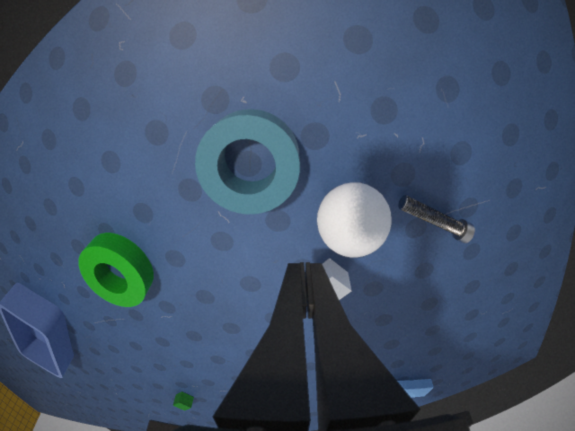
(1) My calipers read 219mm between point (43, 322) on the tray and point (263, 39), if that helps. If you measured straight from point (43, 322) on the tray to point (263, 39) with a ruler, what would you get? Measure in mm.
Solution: 219mm
